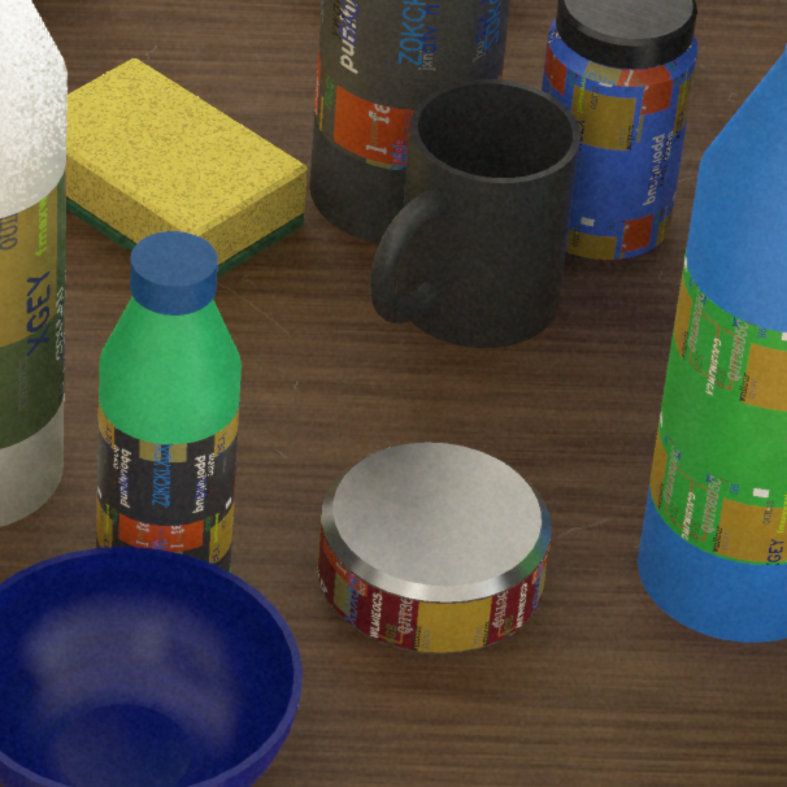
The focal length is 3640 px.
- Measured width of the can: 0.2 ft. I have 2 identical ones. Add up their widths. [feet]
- 0.4 ft.
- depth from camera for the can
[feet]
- Approx. 3.2 ft.
